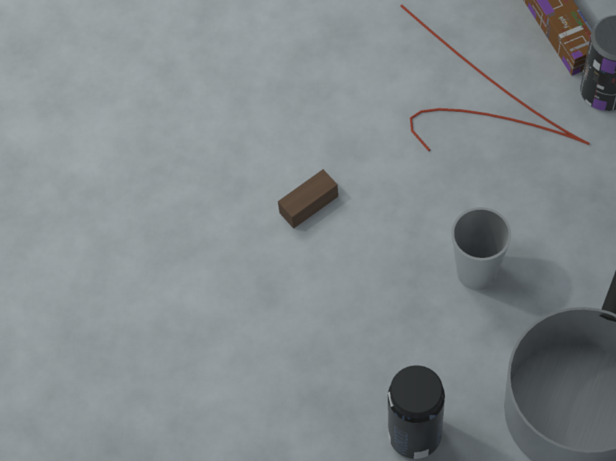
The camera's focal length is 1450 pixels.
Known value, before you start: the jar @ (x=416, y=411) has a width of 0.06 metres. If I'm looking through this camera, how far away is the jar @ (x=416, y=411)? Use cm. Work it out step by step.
True span = 6.0 cm (as stated)
Edges: (388, 411), (443, 411)
Span in pixels = 443 − 388 = 55 px
Depth = focal length × true span ÷ span in pixels = 1450 × 6.0 ÷ 55 = 158.2 cm
